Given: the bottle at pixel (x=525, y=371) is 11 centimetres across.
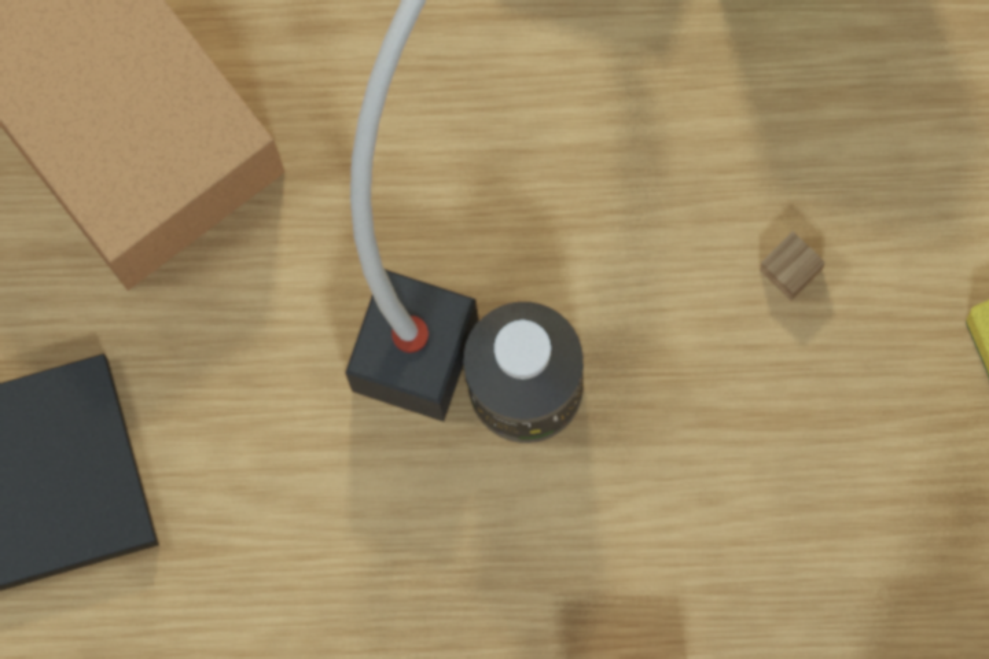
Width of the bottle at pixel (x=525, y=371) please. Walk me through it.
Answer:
Physical size ~ 11.0 cm (as stated)
Answer: 11.0 cm
